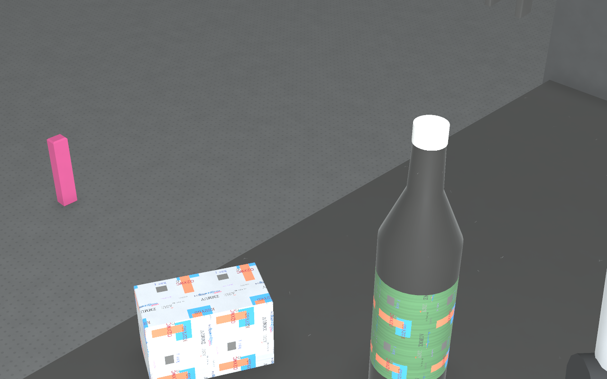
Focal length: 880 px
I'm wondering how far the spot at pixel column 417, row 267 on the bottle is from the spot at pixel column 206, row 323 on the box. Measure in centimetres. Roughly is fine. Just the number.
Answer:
22
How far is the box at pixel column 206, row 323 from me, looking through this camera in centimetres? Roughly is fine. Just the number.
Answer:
85
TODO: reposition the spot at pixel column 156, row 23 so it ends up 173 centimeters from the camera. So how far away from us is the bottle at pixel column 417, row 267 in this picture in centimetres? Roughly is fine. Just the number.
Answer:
75
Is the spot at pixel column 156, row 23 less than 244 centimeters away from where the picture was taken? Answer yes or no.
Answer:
no
